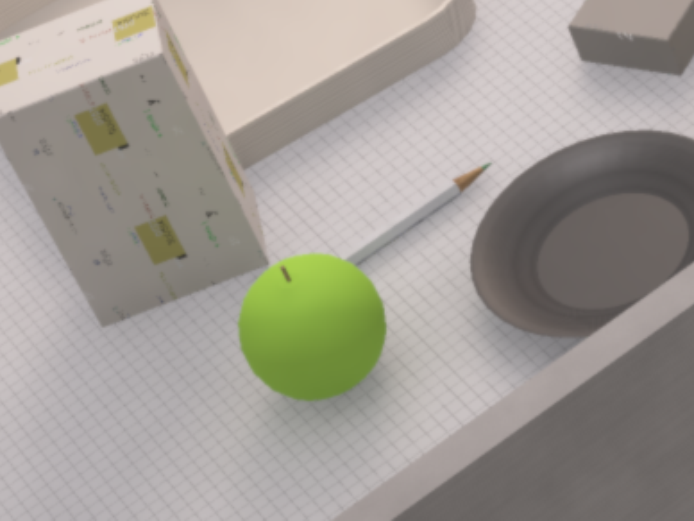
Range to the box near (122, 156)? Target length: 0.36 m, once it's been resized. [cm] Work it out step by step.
Physical span ≈ 17.3 cm
Edges: (52, 20), (189, 294)
Apparent span = √((189 − 52)² + (294 − 20)²) = 306 px
Focal length ≈ 3640 px
Distance = focal length × physical span / apparent span = 3640 × 17.3 / 306 = 205.8 cm
